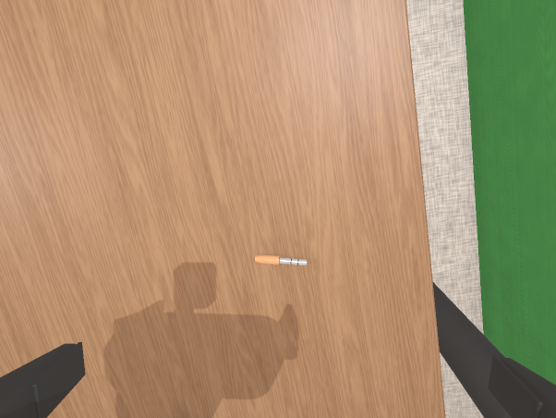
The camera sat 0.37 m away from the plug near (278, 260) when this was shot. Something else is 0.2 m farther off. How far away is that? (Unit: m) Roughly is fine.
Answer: 0.57 m
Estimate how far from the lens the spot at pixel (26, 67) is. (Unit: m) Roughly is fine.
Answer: 0.35 m
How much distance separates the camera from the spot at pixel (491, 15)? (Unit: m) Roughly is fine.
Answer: 0.77 m
